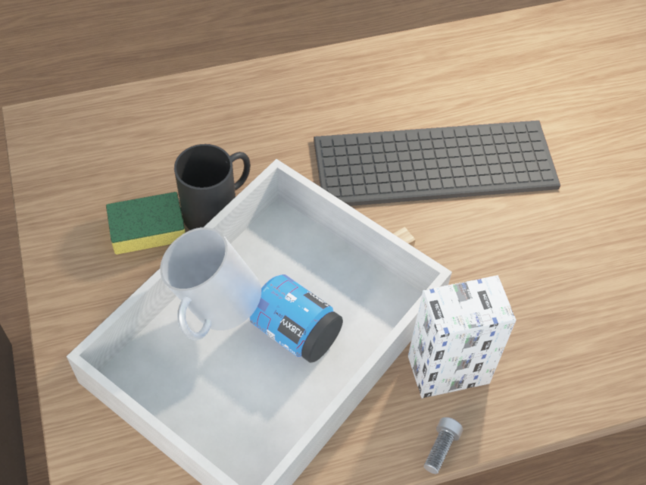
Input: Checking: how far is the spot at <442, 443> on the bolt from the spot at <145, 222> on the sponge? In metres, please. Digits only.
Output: 0.508
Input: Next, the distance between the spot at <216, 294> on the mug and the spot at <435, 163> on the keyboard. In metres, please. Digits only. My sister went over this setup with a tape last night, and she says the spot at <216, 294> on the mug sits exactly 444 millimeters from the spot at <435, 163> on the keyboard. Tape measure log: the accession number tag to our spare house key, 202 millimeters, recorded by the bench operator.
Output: 0.444
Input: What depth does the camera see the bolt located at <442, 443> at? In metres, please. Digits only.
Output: 1.112
